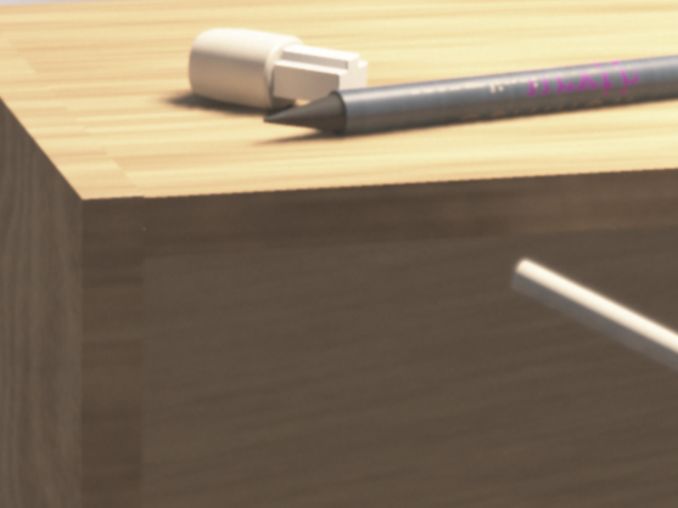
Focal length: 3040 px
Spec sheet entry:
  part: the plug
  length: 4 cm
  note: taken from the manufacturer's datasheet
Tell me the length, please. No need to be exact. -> 4 cm.
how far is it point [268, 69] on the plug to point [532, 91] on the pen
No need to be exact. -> 6 cm.
